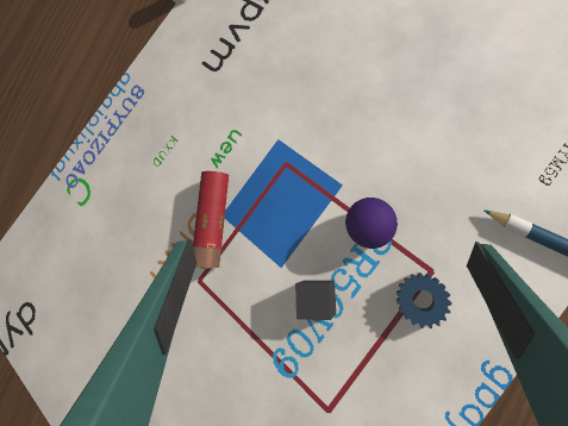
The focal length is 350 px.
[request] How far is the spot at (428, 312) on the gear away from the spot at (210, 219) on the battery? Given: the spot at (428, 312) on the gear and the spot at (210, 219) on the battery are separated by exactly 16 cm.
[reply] 16 cm.
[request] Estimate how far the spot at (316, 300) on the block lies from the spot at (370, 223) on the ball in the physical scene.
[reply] 6.2 cm.
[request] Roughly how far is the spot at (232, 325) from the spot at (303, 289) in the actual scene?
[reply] 7 cm.
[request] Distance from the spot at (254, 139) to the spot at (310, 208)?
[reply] 7.4 cm.
